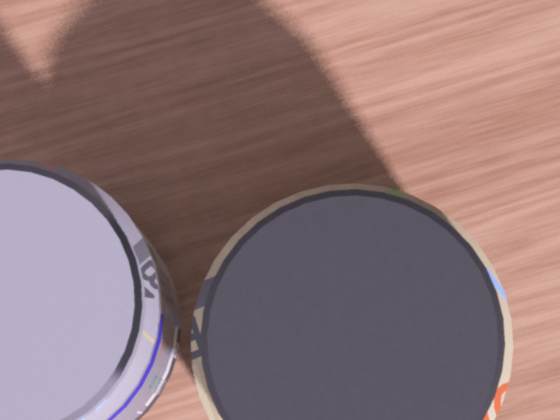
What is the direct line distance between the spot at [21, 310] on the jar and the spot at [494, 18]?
The vector from the spot at [21, 310] on the jar to the spot at [494, 18] has a length of 216 millimeters.

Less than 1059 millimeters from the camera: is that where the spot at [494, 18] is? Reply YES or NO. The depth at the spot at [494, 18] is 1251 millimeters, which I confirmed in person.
NO

